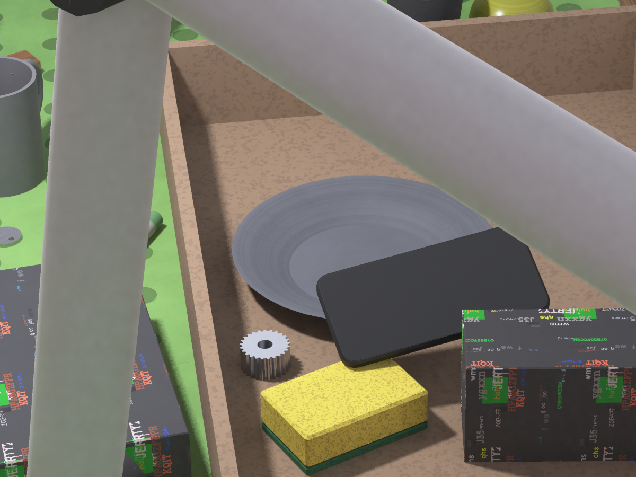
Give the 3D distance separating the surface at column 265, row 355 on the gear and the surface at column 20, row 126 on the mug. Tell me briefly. Estimated: 0.315 meters.
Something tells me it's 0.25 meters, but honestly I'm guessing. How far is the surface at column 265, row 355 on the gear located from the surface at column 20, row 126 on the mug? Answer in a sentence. It's about 0.315 meters.
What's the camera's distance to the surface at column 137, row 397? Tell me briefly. Roughly 1.491 meters from the viewpoint.
